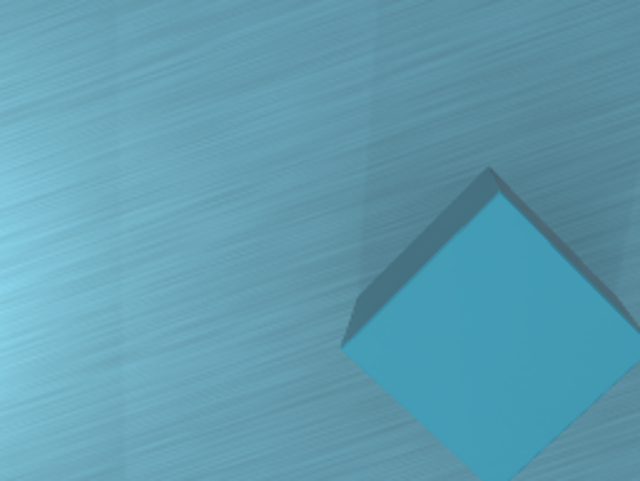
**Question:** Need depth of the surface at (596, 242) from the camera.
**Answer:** approximately 21.6 cm

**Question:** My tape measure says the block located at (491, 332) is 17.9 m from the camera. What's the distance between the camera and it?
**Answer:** About 17.9 cm, going by the photo. Is 17.9 m a typo?

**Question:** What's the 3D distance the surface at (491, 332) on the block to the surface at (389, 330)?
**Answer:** approximately 1.9 cm

